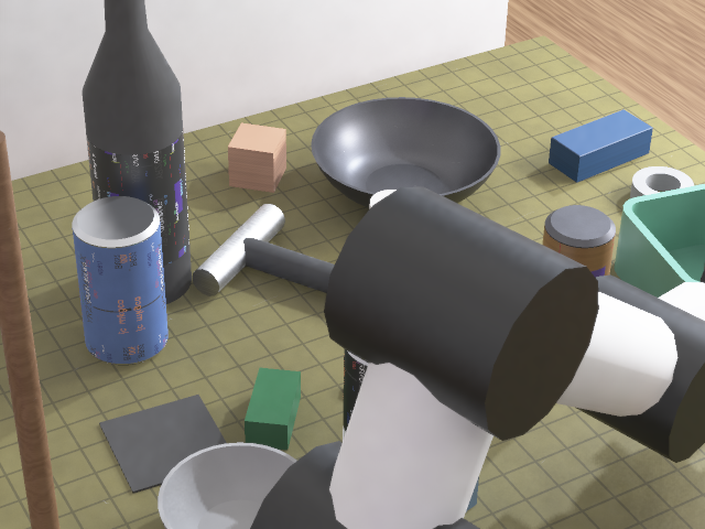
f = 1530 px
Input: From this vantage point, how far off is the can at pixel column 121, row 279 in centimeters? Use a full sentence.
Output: The distance from the camera to the can at pixel column 121, row 279 is 115.1 centimetres.
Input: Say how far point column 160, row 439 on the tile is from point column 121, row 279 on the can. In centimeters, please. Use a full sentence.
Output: Point column 160, row 439 on the tile and point column 121, row 279 on the can are 12.4 centimetres apart.
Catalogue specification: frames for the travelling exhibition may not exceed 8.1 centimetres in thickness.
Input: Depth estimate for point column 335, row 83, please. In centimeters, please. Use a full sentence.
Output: The depth of point column 335, row 83 is 166.1 centimetres.
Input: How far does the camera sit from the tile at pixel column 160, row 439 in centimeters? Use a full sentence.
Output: In camera coordinates, the tile at pixel column 160, row 439 has a depth of 113.6 centimetres.
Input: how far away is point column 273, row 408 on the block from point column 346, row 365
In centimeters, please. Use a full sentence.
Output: From point column 273, row 408 on the block to point column 346, row 365 it is 10.1 centimetres.
